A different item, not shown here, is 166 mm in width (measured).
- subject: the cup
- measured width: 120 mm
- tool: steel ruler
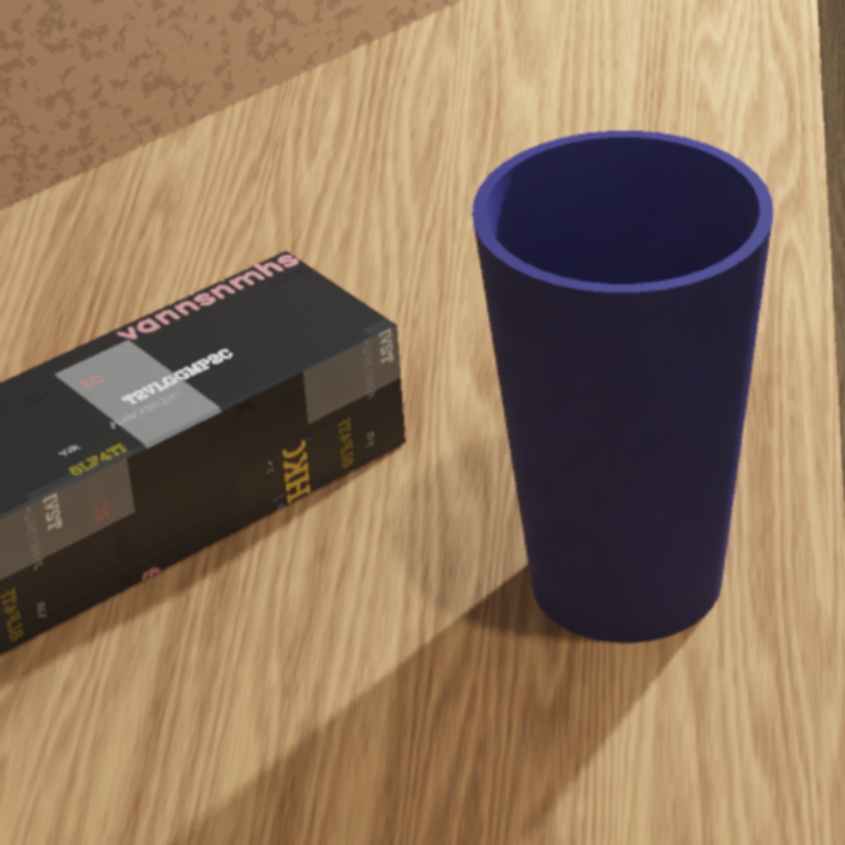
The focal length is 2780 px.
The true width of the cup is 120 mm.
